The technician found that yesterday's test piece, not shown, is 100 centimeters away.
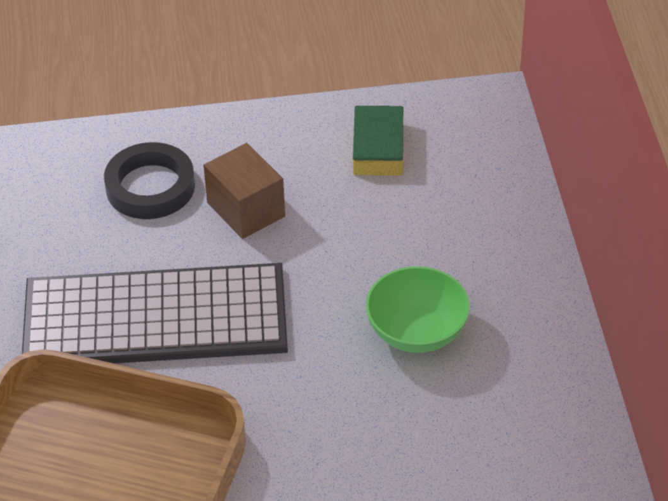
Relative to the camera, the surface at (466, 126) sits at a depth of 232 centimeters.
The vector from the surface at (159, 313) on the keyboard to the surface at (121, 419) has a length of 15 centimeters.
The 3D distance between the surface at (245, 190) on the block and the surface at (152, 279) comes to 15 centimeters.
